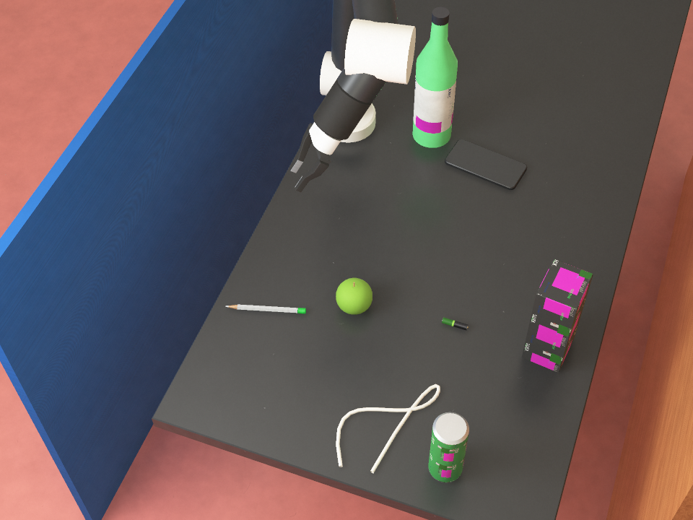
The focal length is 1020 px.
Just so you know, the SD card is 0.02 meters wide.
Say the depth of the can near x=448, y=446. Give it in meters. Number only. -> 1.48
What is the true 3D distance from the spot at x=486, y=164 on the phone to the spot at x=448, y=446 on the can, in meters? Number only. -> 0.68
